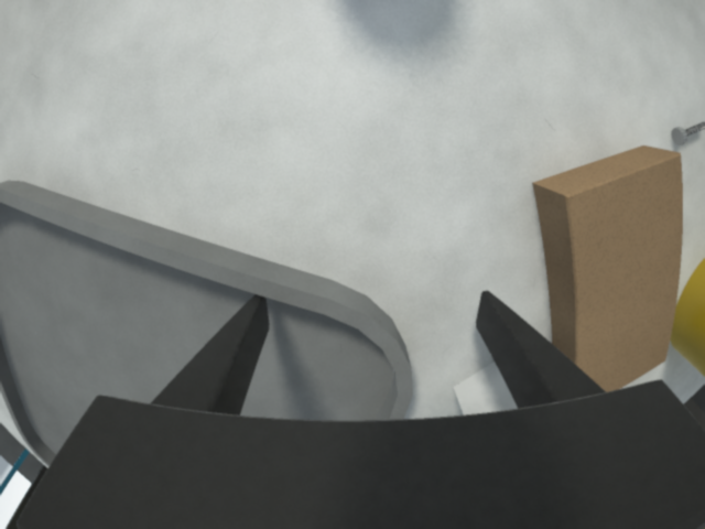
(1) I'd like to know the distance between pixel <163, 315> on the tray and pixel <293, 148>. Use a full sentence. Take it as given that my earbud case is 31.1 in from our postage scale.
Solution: Taking depth into account, pixel <163, 315> on the tray and pixel <293, 148> are 3.9 in apart.
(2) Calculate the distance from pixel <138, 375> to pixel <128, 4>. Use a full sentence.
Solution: The segment joining pixel <138, 375> and pixel <128, 4> has a length of 7.3 in.
